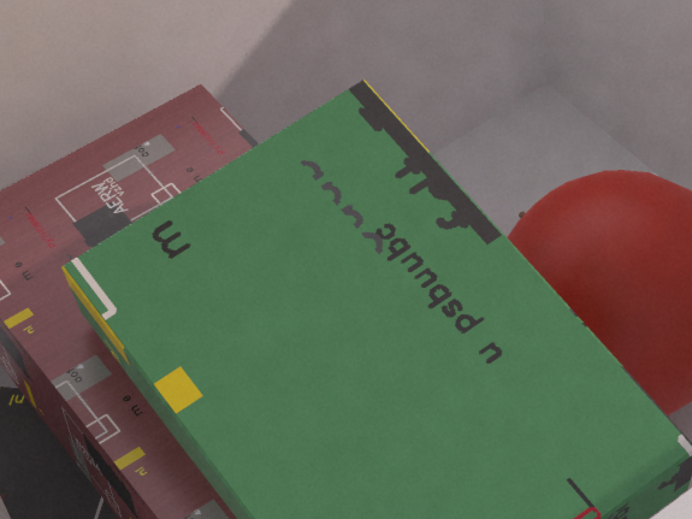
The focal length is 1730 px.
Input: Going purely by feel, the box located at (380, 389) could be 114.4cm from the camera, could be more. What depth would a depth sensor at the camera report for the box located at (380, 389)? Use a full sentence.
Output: Measured from the camera, the box located at (380, 389) is 42.9cm away.
